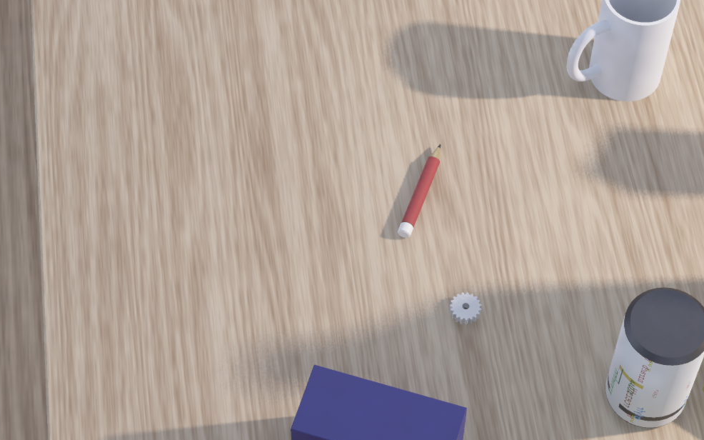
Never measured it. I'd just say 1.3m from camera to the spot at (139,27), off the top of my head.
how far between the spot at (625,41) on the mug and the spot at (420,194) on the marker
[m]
0.2
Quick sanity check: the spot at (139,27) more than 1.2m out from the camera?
yes
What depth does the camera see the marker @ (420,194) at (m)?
1.5
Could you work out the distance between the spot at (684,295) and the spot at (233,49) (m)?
0.5
